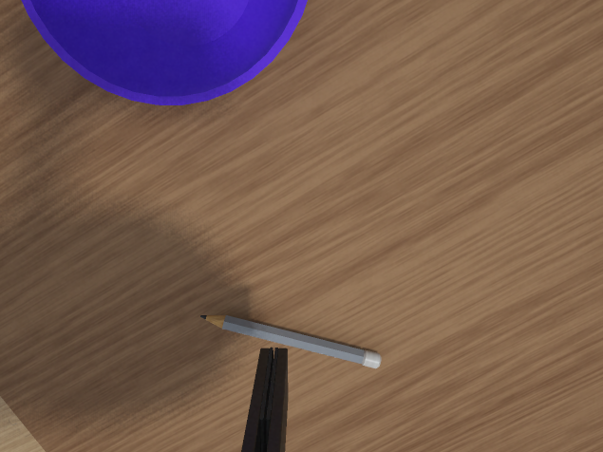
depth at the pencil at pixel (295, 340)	208 mm.
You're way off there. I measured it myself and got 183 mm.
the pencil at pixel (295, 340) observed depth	183 mm.
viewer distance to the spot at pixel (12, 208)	179 mm.
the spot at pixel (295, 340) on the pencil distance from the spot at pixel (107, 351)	80 mm.
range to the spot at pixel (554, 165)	173 mm.
